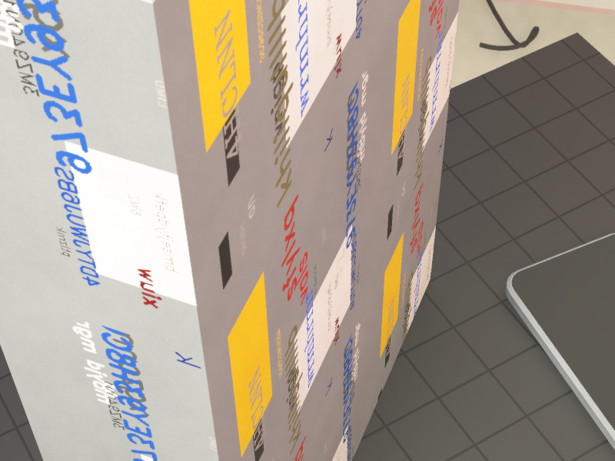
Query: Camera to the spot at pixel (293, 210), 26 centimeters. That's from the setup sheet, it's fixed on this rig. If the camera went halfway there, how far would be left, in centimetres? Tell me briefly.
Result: It works out to 13 centimeters.
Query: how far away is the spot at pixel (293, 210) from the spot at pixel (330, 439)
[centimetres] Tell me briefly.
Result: Straight line: 13.3 centimeters.
